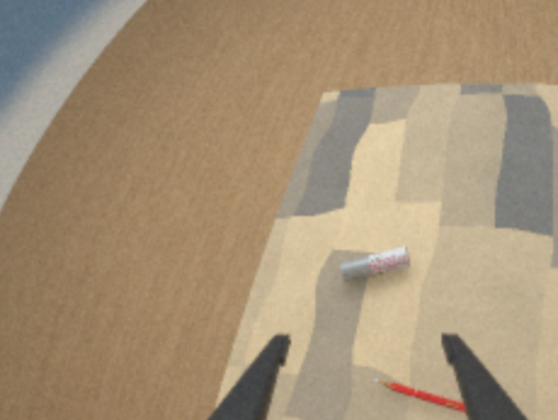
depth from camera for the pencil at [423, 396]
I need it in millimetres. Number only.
314
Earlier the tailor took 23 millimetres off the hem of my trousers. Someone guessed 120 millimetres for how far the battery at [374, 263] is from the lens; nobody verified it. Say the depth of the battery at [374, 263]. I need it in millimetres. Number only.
395
